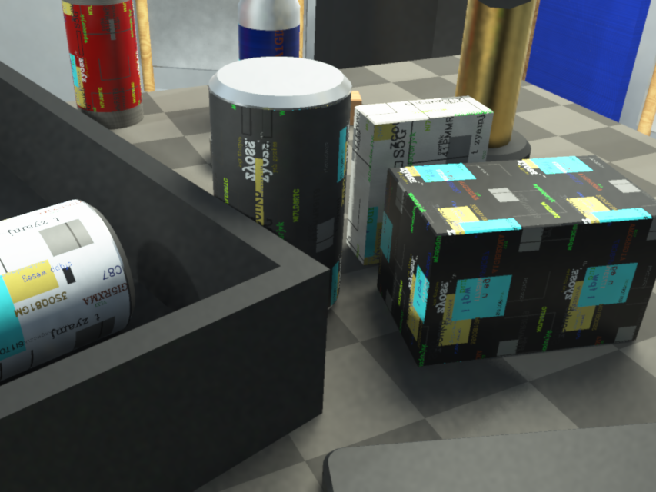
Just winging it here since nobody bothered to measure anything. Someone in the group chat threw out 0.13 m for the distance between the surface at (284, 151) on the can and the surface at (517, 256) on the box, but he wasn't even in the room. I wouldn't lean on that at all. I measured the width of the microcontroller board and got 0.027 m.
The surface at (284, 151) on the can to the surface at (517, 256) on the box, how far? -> 0.114 m
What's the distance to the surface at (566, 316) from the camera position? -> 0.346 m
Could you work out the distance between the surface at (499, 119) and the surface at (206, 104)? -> 0.281 m
